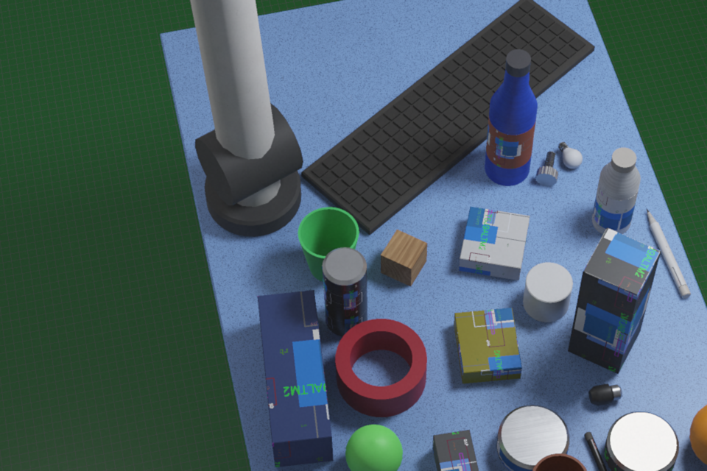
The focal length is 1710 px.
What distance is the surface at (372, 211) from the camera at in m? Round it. 2.2 m
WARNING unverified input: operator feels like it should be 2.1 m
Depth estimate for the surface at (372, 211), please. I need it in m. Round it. 2.2 m
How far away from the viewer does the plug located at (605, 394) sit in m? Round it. 2.1 m
